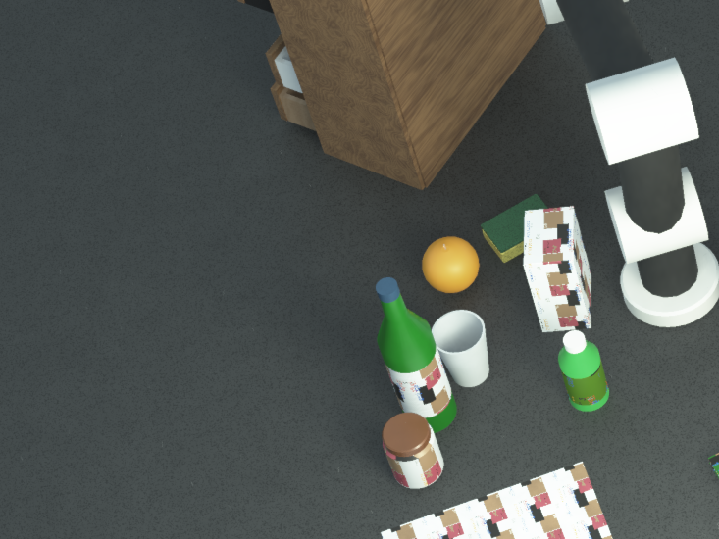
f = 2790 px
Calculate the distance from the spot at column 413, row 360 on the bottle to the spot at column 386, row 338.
About 0.05 m.

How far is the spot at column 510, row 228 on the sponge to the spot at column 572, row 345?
About 0.34 m.

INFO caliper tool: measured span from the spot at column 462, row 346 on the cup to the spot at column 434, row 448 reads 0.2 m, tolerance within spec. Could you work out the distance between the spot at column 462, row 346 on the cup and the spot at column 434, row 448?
0.2 m.

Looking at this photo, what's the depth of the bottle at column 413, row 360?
About 3.78 m.

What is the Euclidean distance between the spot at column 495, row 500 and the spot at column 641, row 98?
About 0.66 m.

